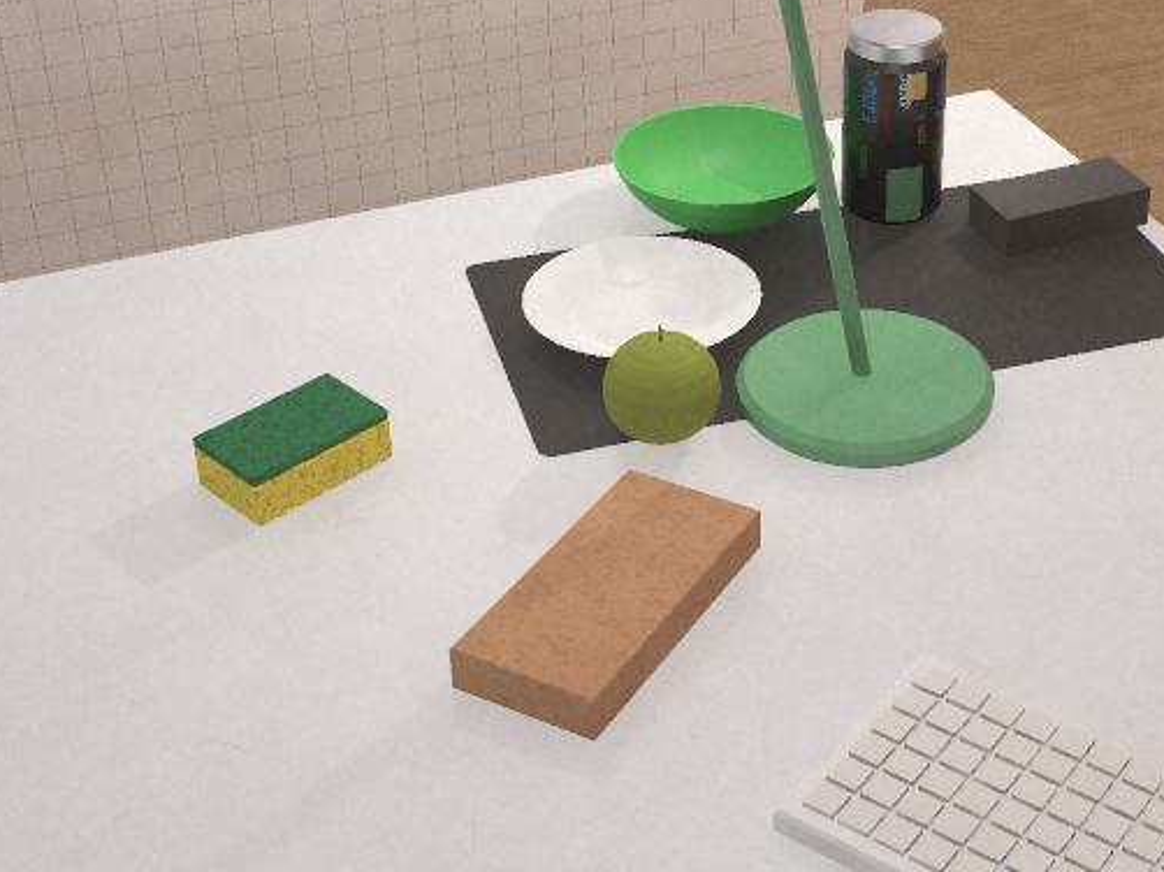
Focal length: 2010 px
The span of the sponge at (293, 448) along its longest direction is 102 mm.
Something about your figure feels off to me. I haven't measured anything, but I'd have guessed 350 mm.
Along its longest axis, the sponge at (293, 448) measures 102 mm.
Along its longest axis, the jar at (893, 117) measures 150 mm.
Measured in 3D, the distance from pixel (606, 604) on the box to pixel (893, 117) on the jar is 469 mm.
